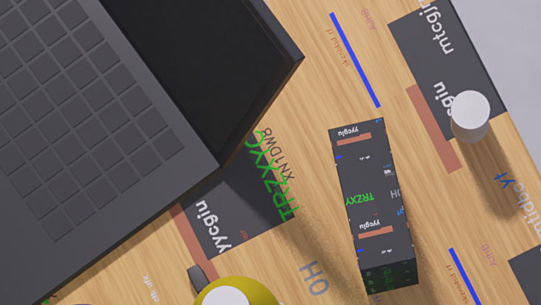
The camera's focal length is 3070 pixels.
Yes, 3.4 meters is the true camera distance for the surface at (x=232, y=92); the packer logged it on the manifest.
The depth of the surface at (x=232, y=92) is 3.4 meters.
